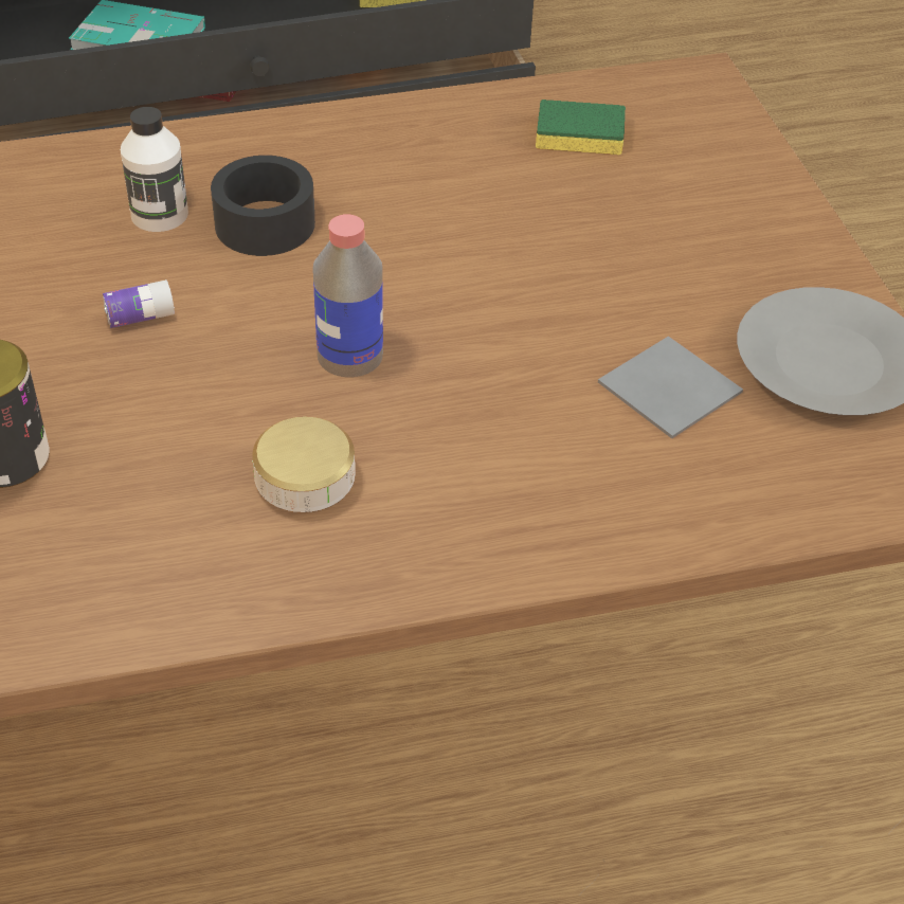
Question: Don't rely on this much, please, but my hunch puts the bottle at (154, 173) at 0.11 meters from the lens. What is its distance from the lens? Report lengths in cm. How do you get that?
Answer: Physical span ≈ 12.5 cm
Endpoints: (144, 106), (162, 231)
Span in the image = √((162 − 144)² + (231 − 106)²) = 126 px
Focal length ≈ 1470 px
Depth = focal length × physical span ÷ span in the image = 1470 × 12.5 ÷ 126 = 145.8 cm
